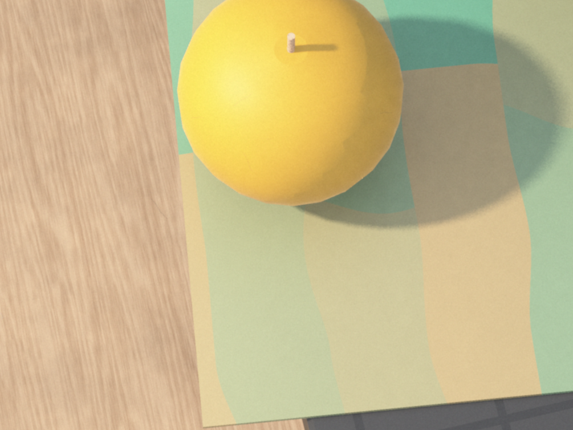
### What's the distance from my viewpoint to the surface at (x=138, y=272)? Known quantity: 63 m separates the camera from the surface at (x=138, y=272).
I think there's been a mix-up: it looks like 63 in, not 63 m.

